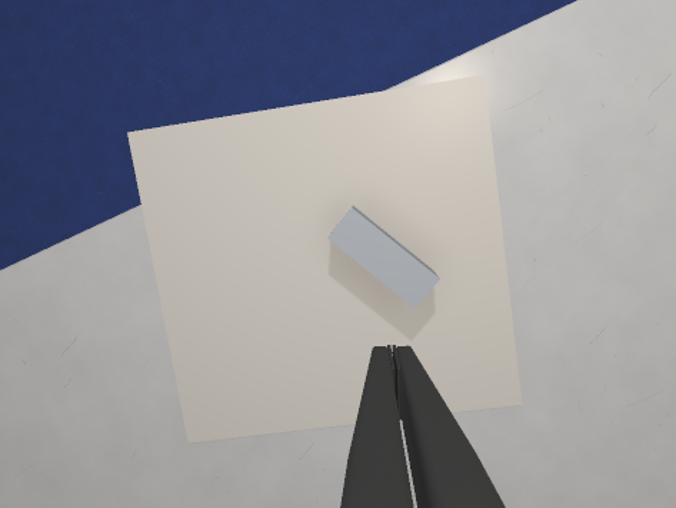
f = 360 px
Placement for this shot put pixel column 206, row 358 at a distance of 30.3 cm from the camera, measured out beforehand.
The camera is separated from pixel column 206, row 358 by 30.3 cm.
